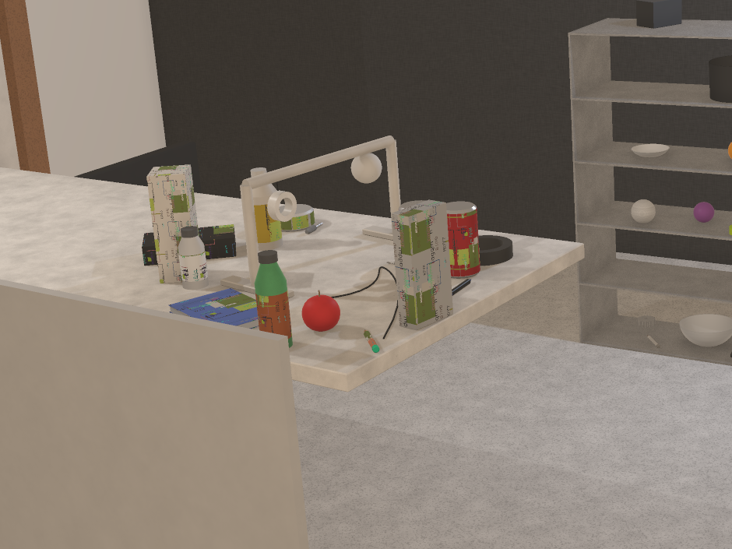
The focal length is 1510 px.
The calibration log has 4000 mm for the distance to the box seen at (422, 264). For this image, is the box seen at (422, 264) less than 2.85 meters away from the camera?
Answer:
No.
